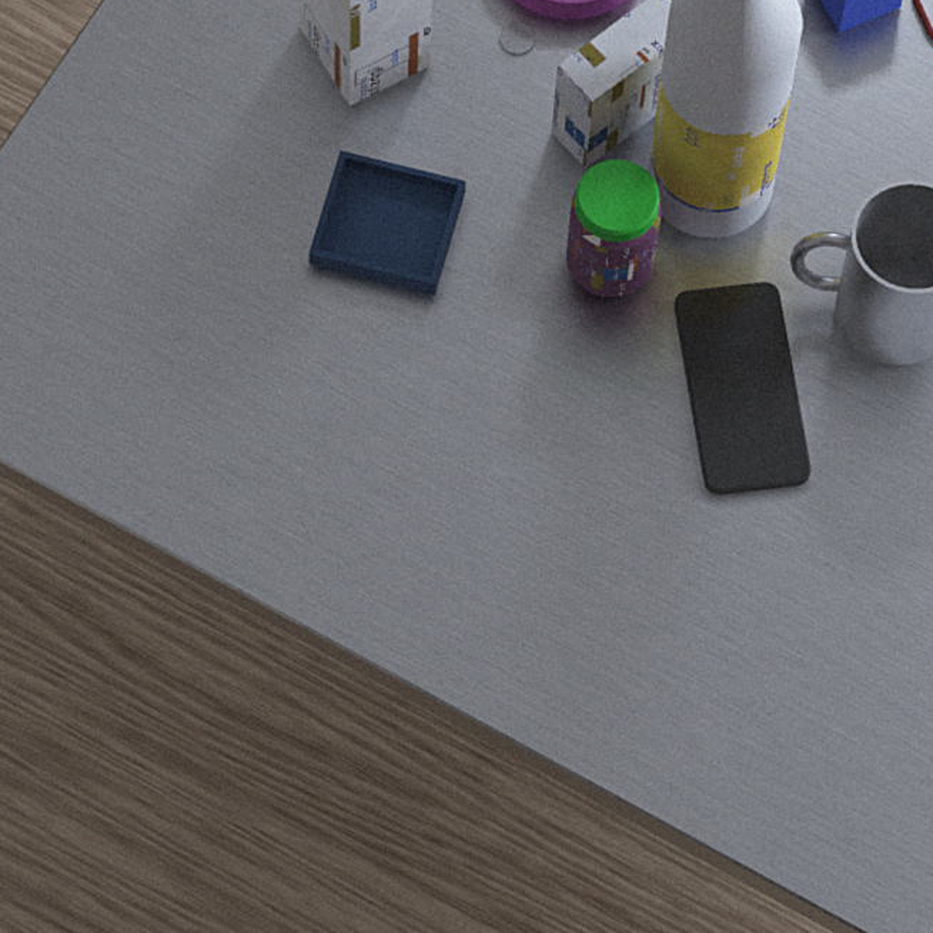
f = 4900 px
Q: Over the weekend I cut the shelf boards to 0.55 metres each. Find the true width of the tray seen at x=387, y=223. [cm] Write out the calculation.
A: Depth ~ 340.5 cm
Edge pixels: (323, 206), (452, 238)
Size in pixels = sqrt((452 - 323)**2 + (238 - 206)**2) = 133 px
Real size = depth * size in pixels / focal length = 340.5 * 133 / 4900 = 9.2 cm
